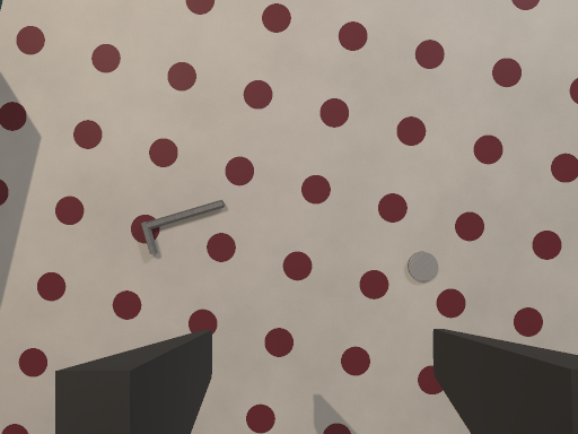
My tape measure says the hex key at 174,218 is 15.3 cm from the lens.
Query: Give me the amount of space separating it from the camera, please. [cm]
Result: 15.3 cm
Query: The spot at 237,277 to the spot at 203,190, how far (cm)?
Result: 4.6 cm
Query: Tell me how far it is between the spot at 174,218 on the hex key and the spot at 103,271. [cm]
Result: 4.5 cm
